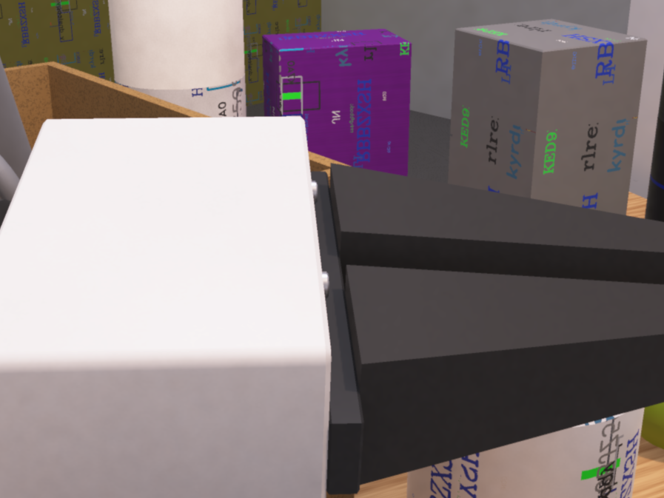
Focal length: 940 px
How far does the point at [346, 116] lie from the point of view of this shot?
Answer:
66.4 centimetres
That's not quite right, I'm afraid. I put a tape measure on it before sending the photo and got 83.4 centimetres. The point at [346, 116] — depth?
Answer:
83.4 centimetres
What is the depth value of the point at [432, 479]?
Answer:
44 centimetres
